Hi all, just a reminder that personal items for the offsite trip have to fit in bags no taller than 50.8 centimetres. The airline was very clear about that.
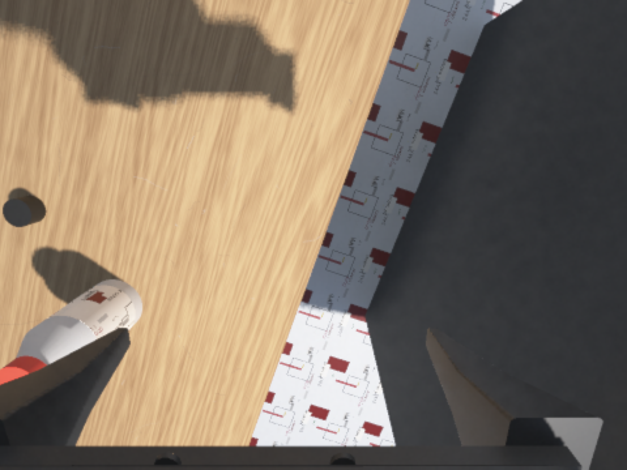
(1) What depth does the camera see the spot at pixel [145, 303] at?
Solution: About 37.3 centimetres.
